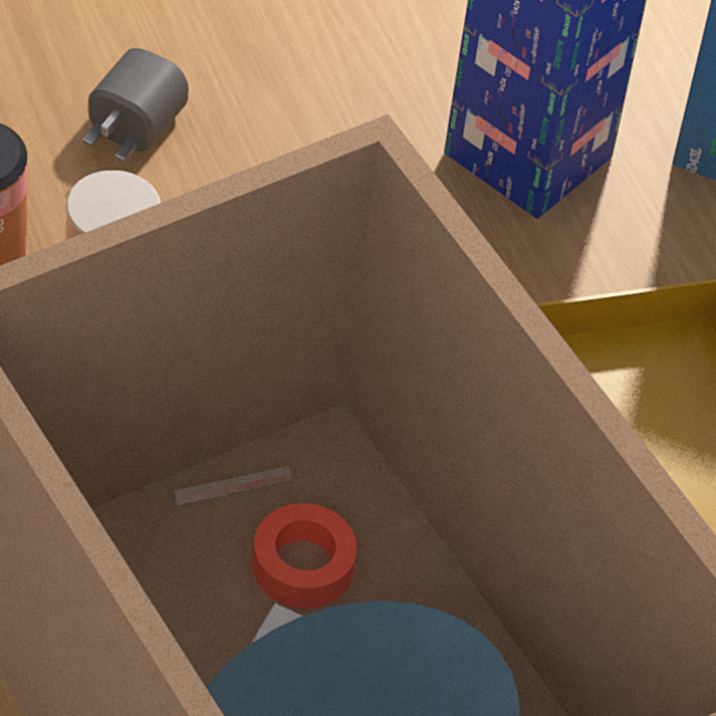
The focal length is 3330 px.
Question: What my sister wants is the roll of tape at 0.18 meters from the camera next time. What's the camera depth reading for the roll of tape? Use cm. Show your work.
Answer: True span ≈ 5.3 cm
Edges: (253, 549), (354, 562)
Span in pixels = √((354 − 253)² + (562 − 549)²) = 102 px
Depth = focal length × true span ÷ span in pixels = 3330 × 5.3 ÷ 102 = 173.0 cm
